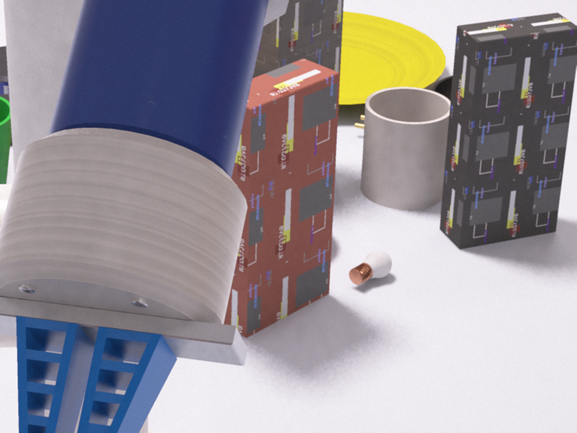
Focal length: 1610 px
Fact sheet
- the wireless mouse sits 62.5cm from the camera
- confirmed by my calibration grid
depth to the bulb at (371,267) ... 127.1cm
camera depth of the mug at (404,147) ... 136.2cm
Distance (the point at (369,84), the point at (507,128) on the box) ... 33.7cm
